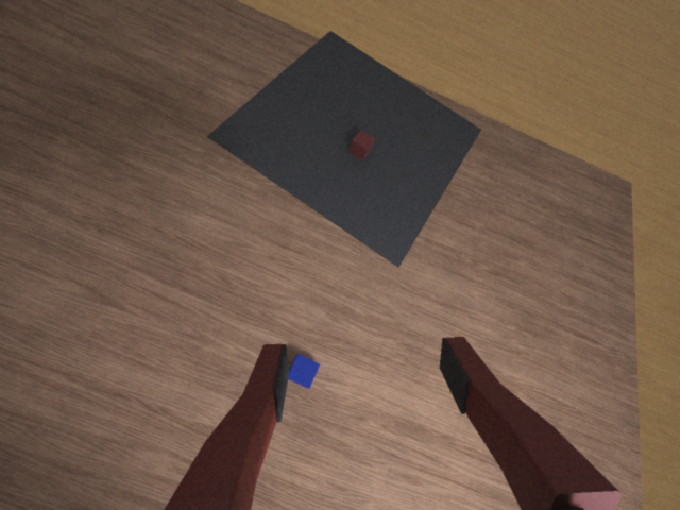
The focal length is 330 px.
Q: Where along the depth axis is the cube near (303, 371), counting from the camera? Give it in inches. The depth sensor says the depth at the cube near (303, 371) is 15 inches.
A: 15 inches
